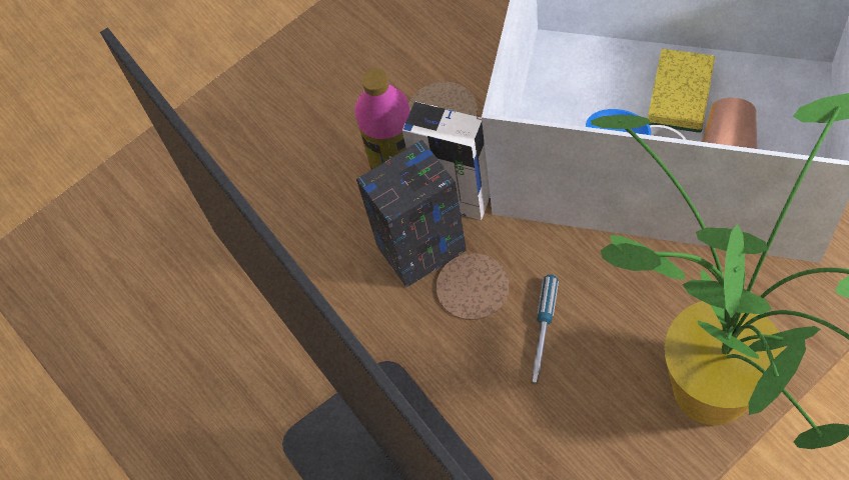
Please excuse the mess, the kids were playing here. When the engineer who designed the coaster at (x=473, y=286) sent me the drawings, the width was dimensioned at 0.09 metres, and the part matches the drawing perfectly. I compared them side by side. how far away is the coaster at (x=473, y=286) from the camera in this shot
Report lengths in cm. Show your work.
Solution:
Physical size = 9.0 cm (given)
Endpoints: (437, 286), (508, 286)
Apparent size = 508 − 437 = 71 px
Focal length ≈ 1130 px
Depth = focal length × physical size ÷ apparent size = 1130 × 9.0 ÷ 71 = 143.2 cm
